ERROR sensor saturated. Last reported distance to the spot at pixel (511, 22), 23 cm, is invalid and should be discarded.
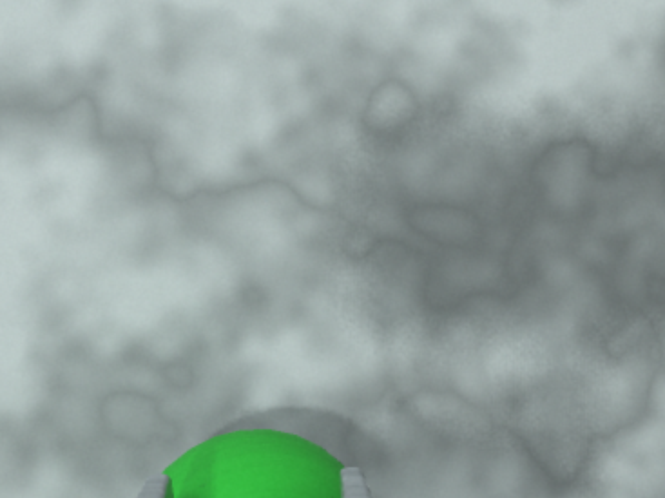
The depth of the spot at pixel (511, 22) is 17.8 cm.
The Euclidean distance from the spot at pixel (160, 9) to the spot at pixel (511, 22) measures 7.2 cm.
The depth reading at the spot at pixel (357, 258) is 17.2 cm.
